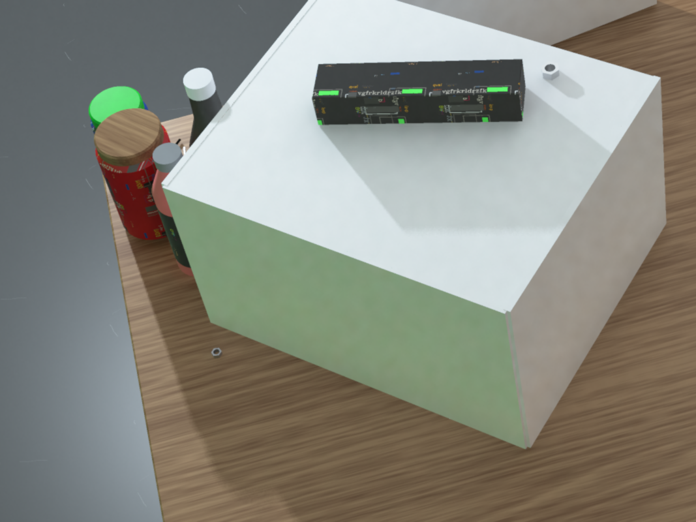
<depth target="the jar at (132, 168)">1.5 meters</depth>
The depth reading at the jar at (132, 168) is 1.5 meters.
